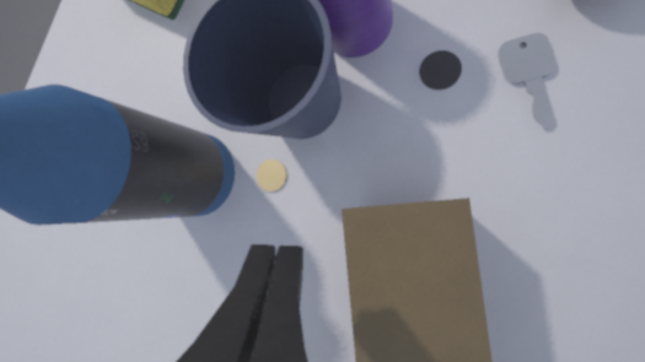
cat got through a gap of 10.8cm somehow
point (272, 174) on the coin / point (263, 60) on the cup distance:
7.4cm
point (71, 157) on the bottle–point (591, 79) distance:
25.5cm
